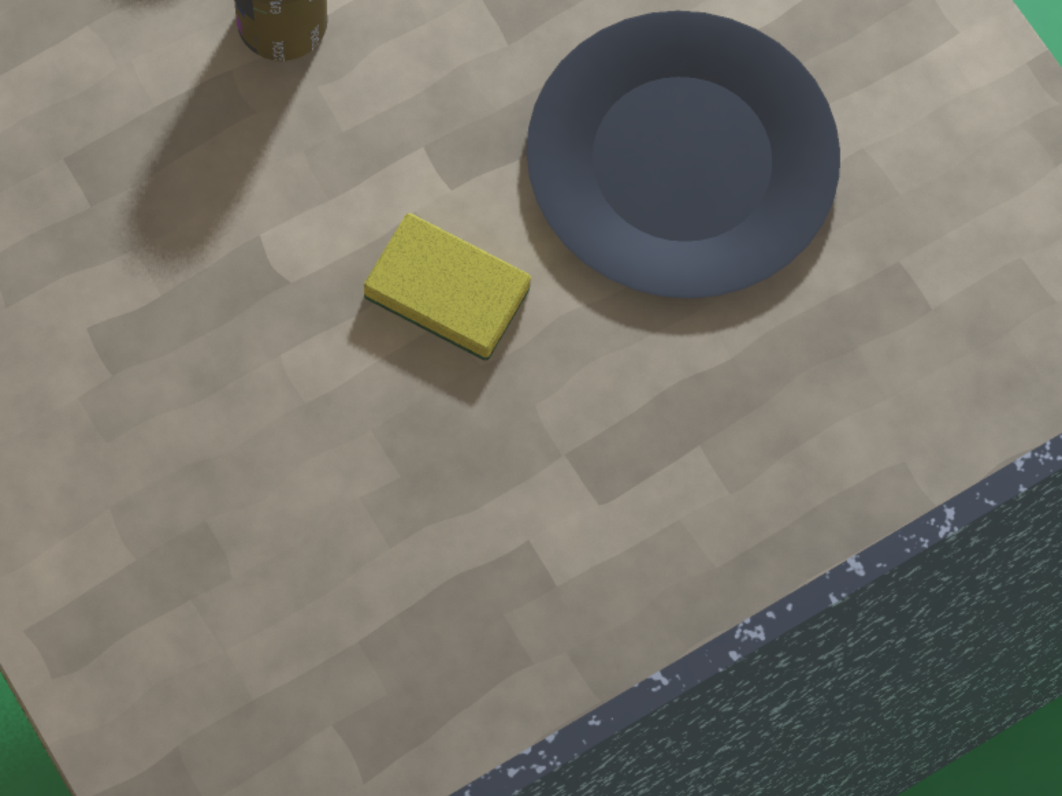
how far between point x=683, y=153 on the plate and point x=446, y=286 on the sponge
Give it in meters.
It comes to 0.21 m.
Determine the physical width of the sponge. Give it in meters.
My estimate is 0.07 m.
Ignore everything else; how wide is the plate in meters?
About 0.23 m across.
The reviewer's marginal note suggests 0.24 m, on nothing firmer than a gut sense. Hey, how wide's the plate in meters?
Around 0.23 m, I'd say.
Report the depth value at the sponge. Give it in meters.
2.47 m or so.
